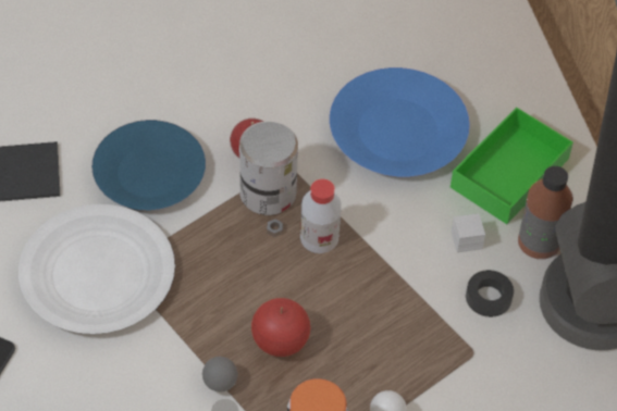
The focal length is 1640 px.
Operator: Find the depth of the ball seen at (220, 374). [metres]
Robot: 1.94 metres, roughly.
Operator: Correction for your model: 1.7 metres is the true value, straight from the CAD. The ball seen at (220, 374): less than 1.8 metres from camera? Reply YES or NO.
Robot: YES
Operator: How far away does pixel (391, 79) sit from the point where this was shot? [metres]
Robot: 1.97 metres from the camera.
